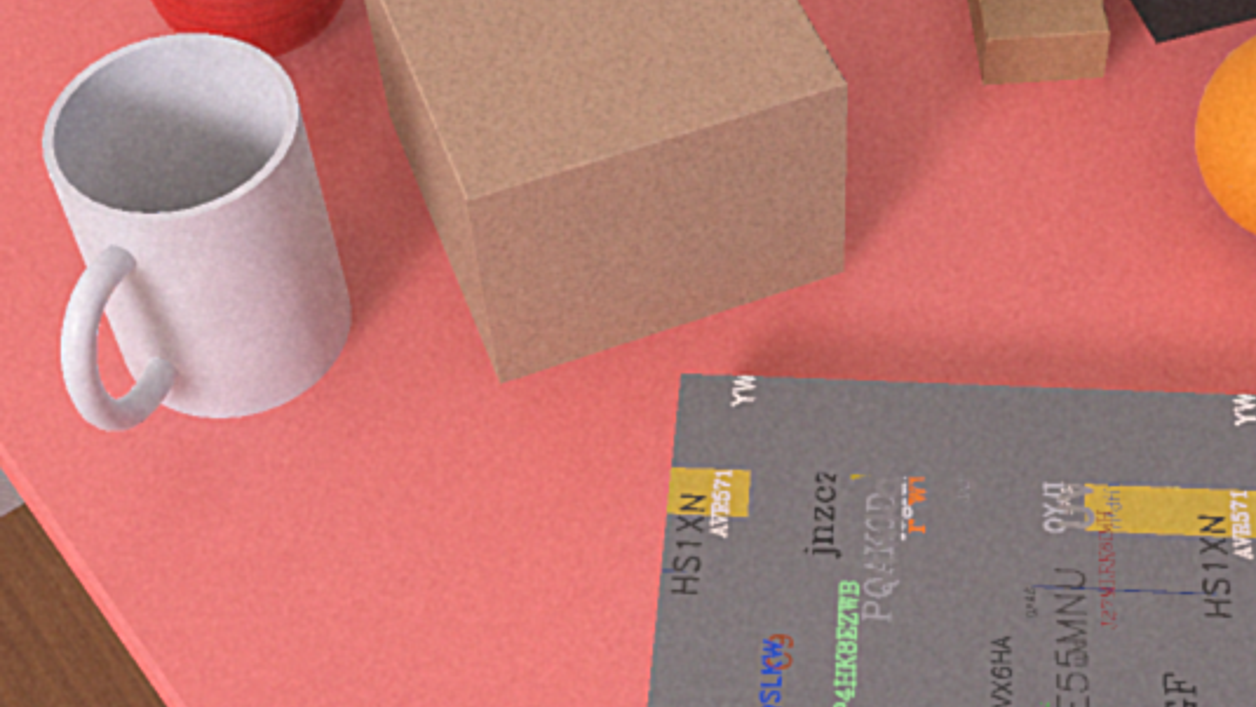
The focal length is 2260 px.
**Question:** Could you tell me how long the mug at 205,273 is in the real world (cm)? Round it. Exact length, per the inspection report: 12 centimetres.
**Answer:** 12

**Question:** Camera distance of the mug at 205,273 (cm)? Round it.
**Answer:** 66

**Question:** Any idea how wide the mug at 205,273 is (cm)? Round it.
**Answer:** 7

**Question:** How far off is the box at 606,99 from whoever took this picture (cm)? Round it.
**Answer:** 67

